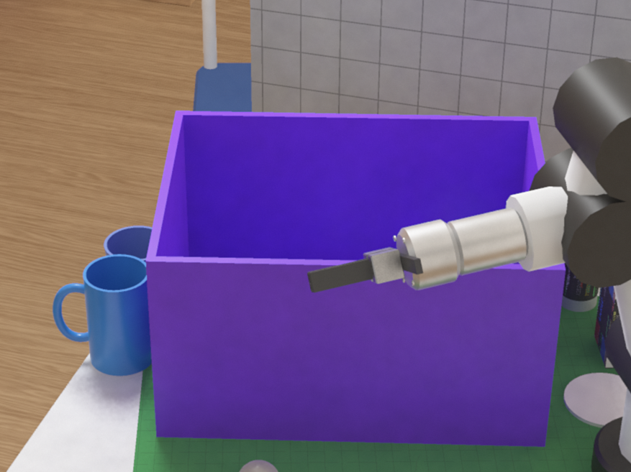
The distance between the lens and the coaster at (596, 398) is 1.7 meters.
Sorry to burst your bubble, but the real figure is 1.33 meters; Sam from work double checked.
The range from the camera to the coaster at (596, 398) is 1.33 meters.
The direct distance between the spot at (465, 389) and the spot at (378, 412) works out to 0.07 meters.
